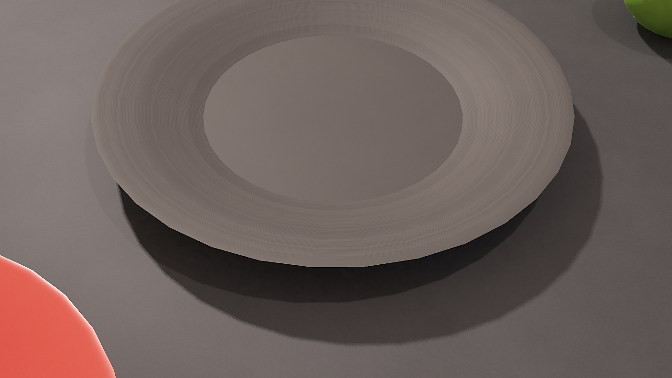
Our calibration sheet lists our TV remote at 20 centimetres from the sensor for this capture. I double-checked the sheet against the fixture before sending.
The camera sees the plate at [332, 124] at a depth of 29 centimetres.
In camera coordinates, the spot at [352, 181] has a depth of 27 centimetres.
